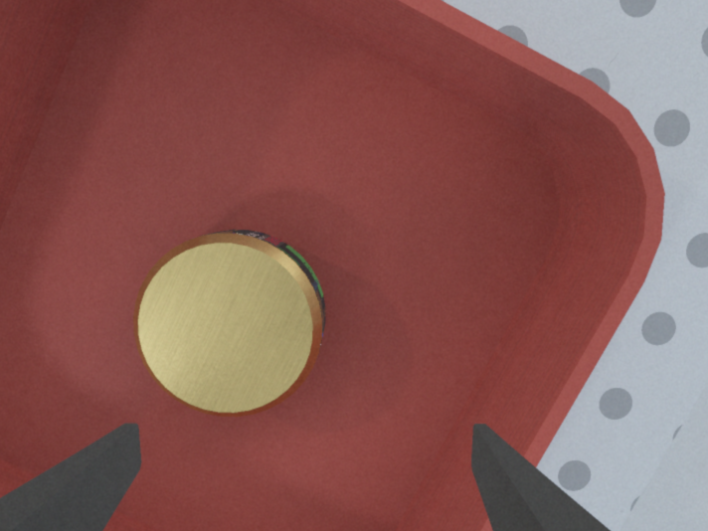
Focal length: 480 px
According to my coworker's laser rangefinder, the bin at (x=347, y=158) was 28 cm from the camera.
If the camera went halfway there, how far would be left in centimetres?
14
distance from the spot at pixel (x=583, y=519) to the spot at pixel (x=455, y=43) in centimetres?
18.1
